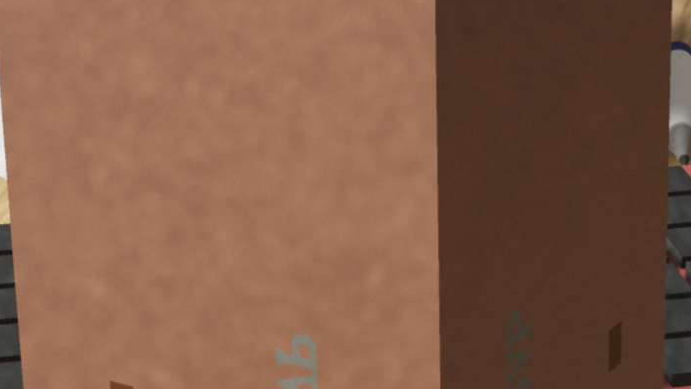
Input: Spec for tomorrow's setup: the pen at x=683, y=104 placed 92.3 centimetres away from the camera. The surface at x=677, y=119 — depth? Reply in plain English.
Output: Around 66.4 centimetres.
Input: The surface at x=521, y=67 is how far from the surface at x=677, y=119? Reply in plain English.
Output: That's roughly 34 centimetres.
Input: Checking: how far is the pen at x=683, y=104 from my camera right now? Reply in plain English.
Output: About 67.4 centimetres.
